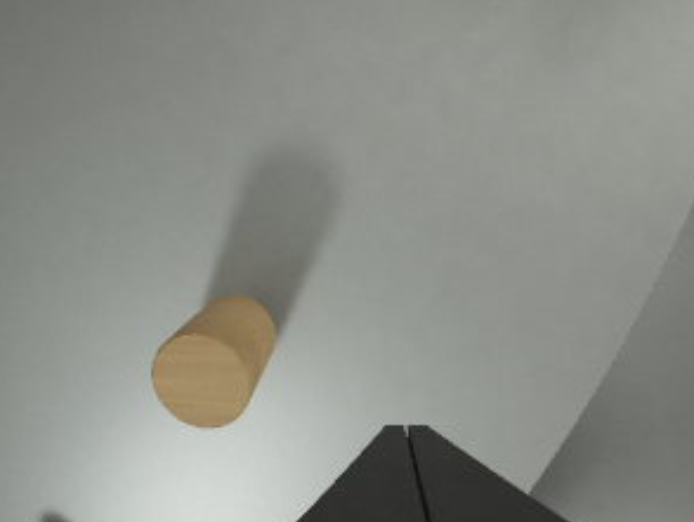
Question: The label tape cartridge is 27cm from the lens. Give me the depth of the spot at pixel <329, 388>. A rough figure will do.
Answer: about 23cm

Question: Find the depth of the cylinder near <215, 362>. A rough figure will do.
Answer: about 17cm

